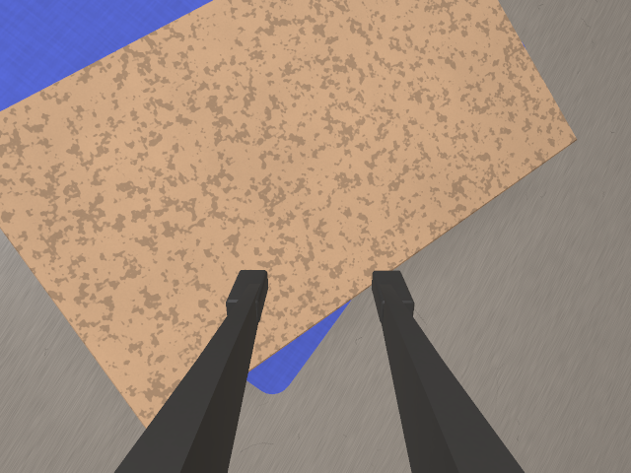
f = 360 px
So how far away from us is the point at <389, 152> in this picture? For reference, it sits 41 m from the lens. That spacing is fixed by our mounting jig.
Roughly 0.171 m. The 41 m figure must have the wrong number or unit.
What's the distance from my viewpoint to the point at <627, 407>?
0.246 m
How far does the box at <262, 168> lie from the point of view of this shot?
0.161 m
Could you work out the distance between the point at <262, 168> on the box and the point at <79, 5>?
0.143 m
